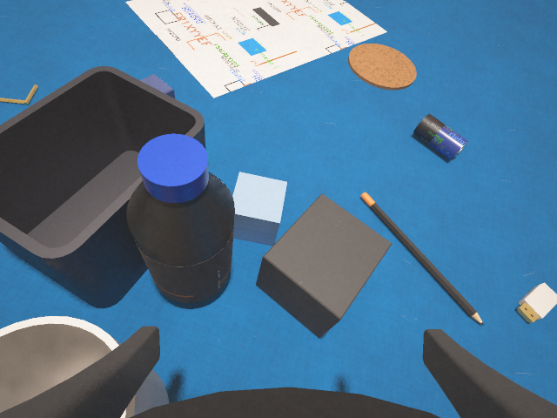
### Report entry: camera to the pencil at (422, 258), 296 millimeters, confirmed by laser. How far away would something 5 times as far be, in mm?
1480 mm.

